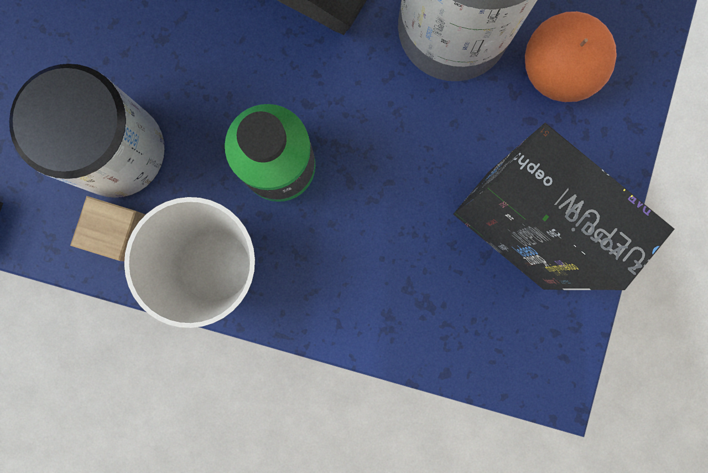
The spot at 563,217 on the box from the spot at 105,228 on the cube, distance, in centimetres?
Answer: Roughly 32 cm
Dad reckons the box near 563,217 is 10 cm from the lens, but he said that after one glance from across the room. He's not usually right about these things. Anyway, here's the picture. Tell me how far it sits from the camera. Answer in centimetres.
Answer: Roughly 42 cm
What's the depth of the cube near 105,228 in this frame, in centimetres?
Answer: Roughly 56 cm
